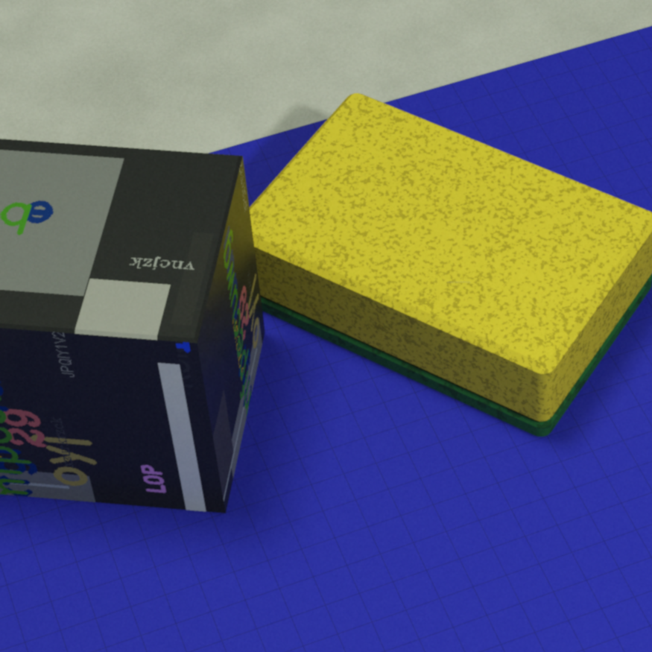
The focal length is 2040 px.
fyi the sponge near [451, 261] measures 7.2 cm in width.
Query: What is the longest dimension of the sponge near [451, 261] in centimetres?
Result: It's 10.8 cm long.
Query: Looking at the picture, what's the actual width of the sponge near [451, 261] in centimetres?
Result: It's 7.2 cm.
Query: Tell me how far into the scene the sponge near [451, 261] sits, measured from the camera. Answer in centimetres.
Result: It's 56.7 cm away.
